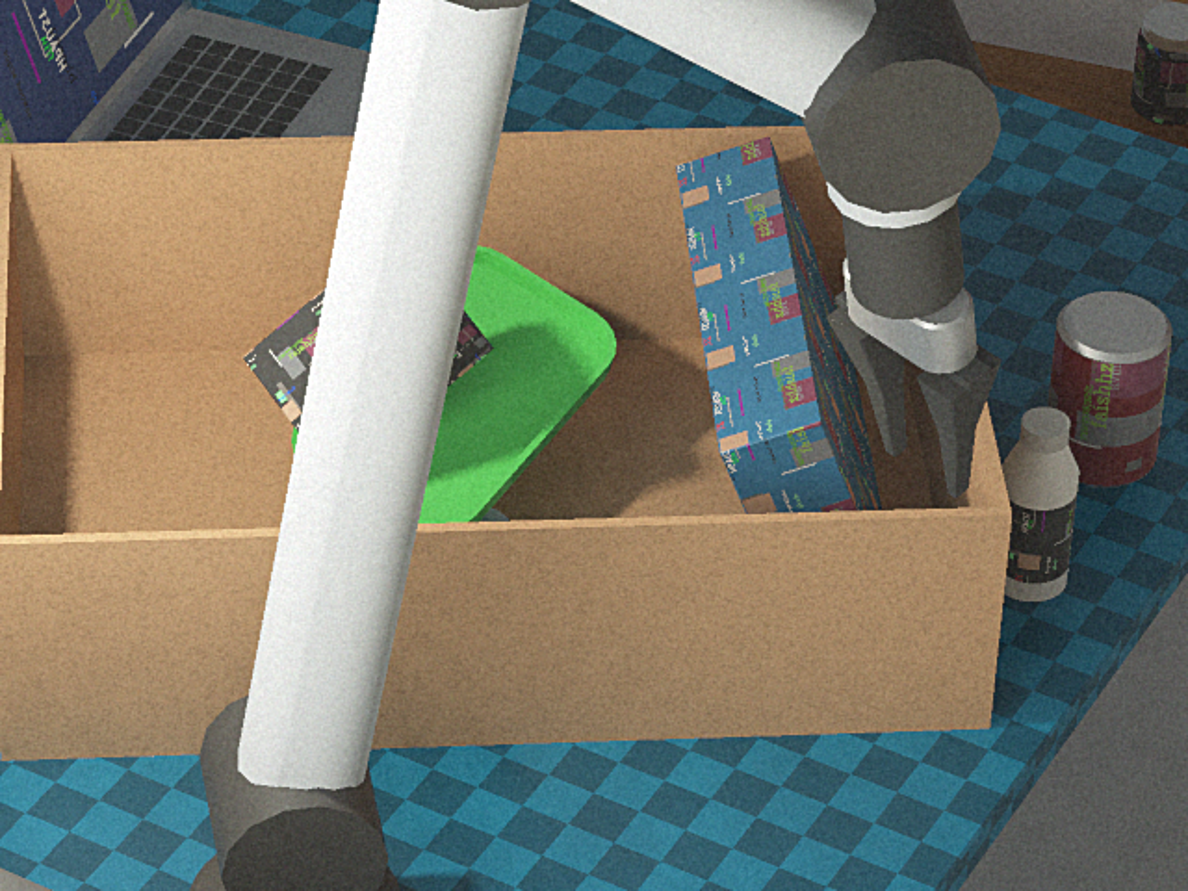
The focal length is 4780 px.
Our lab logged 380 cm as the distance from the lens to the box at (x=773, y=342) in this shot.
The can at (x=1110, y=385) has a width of 9 cm.
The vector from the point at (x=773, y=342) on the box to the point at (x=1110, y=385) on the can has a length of 33 cm.
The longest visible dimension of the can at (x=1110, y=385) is 16 cm.
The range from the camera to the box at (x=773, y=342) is 380 cm.
